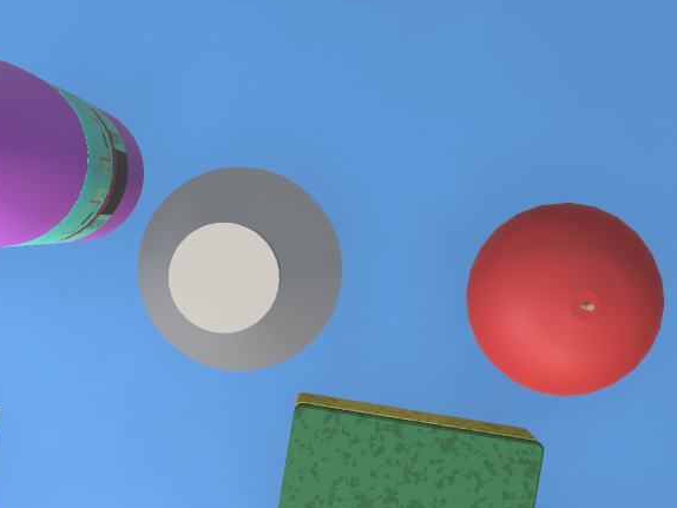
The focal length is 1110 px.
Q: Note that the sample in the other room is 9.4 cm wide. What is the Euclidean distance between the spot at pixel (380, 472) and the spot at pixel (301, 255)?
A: 15.3 cm
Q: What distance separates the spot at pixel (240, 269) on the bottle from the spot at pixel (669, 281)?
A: 25.7 cm
